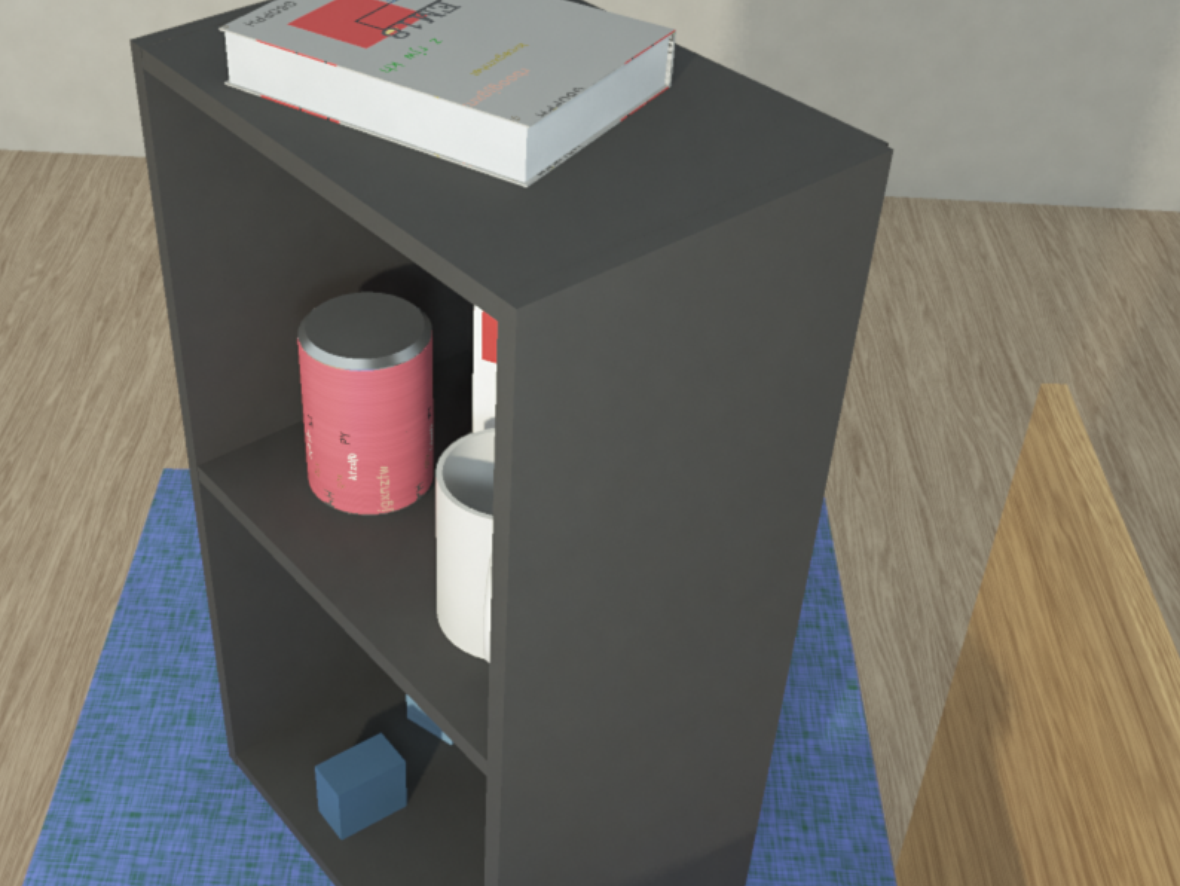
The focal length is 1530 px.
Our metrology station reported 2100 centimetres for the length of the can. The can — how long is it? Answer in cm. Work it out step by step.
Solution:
2100 centimetres can't be right, so I'll go by the picture.
Distance from the camera ≈ 86.5 cm
Endpoints: (364, 293), (367, 514)
Span in pixels = √((367 − 364)² + (514 − 293)²) = 221 px
Actual span = distance from the camera × span in pixels ÷ focal length = 86.5 × 221 ÷ 1530 = 12.5 cm
